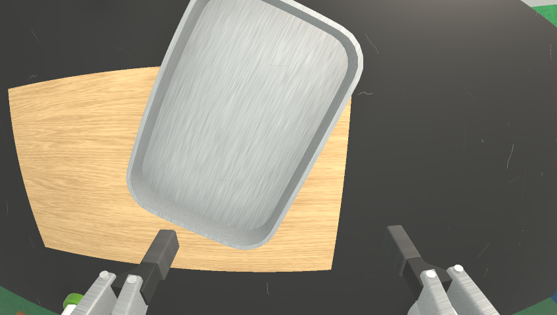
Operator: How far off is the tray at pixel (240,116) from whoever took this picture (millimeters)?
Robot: 257
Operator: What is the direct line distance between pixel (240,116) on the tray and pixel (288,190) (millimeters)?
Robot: 86
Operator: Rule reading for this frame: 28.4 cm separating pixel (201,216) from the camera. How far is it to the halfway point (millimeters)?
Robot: 142
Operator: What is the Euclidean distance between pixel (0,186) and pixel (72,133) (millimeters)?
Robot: 211
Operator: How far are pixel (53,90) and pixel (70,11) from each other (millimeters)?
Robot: 93
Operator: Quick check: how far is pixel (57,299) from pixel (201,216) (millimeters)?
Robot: 385
